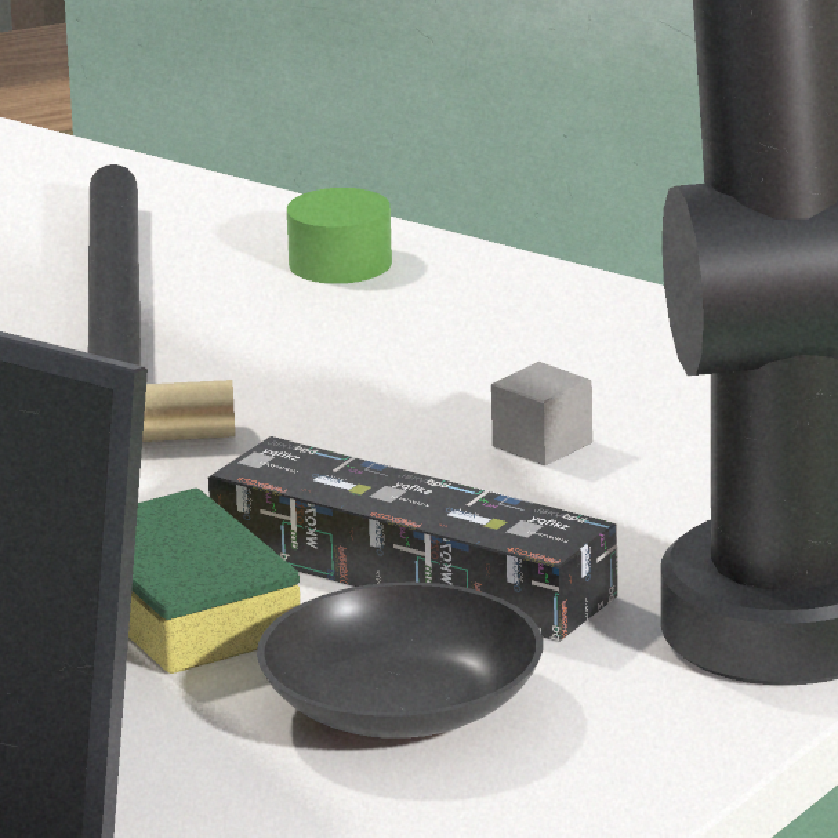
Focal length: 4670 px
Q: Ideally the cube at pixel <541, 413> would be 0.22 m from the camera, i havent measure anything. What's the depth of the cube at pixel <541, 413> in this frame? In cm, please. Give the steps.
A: Real span ≈ 4.5 cm
Edge pixels: (492, 413), (591, 413)
Span in pixels = 591 - 492 = 99 px
Depth = focal length × real span / span in pixels = 4670 × 4.5 / 99 = 212.3 cm
